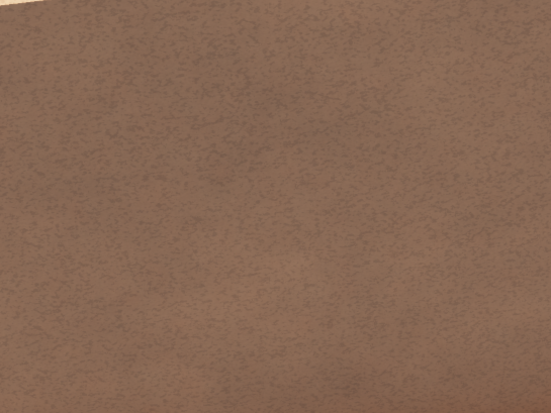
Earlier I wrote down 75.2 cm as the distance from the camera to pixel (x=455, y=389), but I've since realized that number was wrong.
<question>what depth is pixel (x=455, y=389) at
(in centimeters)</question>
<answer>95.2 cm</answer>
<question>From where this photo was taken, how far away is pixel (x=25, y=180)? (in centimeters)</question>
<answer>84.2 cm</answer>
